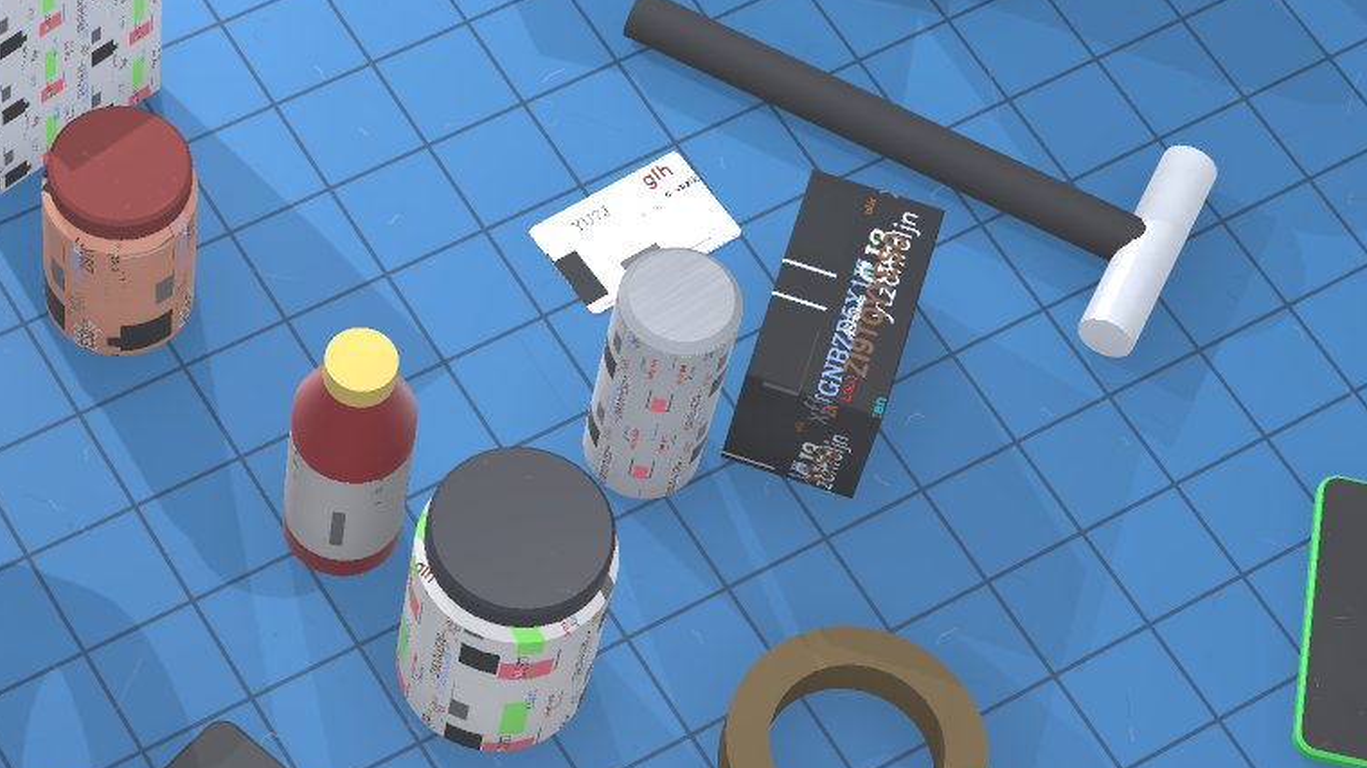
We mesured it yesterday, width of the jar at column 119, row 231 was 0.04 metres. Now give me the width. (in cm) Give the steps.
True size ≈ 4.0 cm (from the question)
So the width is 4.0 cm.
